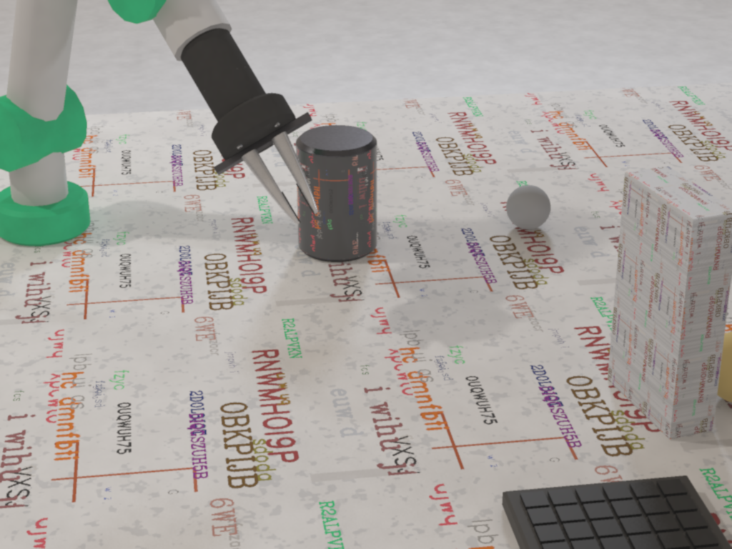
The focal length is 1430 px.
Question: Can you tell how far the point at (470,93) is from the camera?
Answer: I'd estimate 145.2in.

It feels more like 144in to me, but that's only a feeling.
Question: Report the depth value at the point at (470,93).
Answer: The depth is 145.2in.

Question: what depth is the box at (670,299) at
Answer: I'd estimate 39.9in.

